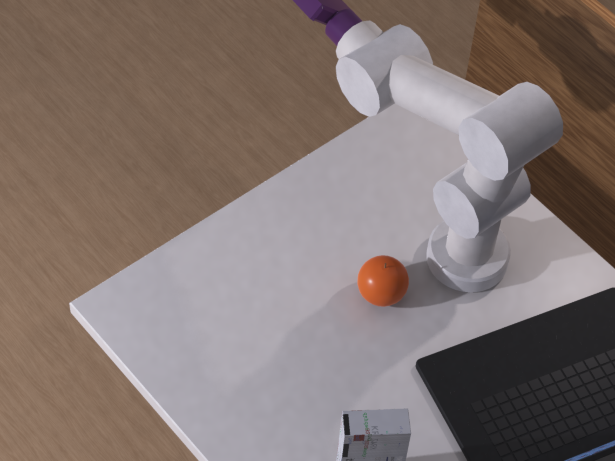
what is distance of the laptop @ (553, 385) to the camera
Around 7.2 ft
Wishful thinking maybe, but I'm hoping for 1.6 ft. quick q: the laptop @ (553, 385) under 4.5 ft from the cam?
Nope
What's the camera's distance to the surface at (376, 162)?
Around 8 ft
